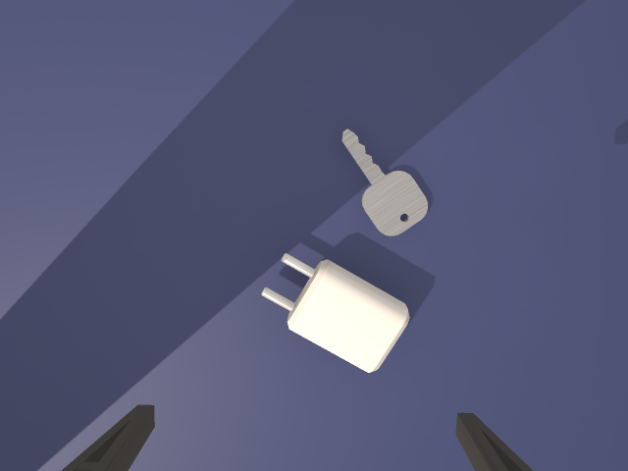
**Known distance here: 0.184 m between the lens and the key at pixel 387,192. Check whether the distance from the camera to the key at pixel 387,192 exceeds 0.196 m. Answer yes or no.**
no

